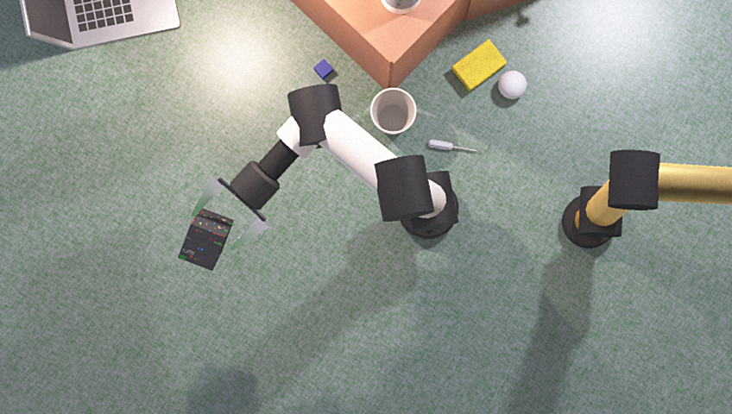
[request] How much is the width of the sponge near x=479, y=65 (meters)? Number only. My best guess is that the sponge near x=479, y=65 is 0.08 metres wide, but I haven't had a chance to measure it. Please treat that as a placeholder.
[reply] 0.06
